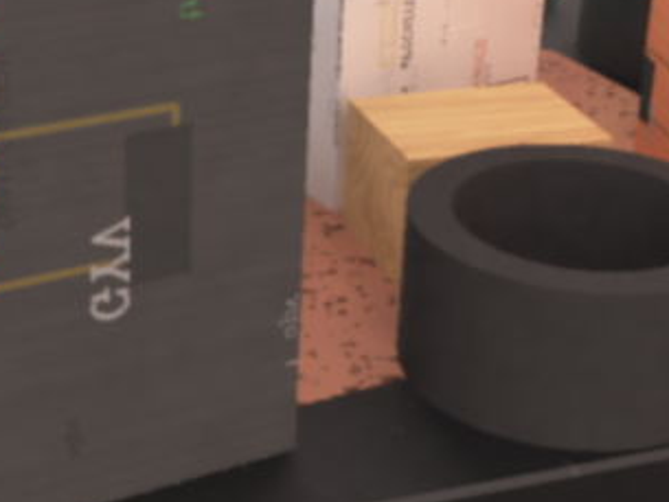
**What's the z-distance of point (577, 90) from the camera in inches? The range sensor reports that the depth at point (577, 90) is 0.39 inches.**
It looks closer to 29.2 inches, so I'd double-check that 0.39 inches.

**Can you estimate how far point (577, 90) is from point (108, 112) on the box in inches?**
Roughly 14.2 inches

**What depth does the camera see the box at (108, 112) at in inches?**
Roughly 16.4 inches

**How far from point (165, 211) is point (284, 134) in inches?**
Roughly 1.4 inches

